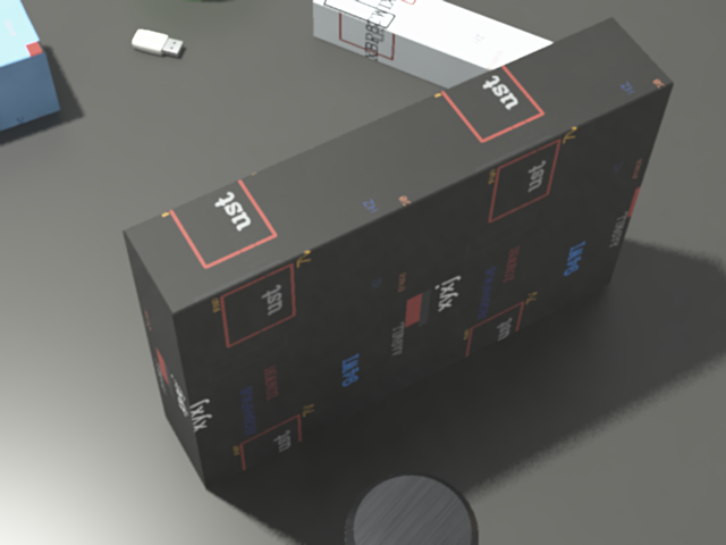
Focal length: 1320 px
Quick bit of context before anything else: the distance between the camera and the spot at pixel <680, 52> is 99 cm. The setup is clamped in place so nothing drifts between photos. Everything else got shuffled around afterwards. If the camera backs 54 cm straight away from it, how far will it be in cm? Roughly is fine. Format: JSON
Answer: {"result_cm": 153}
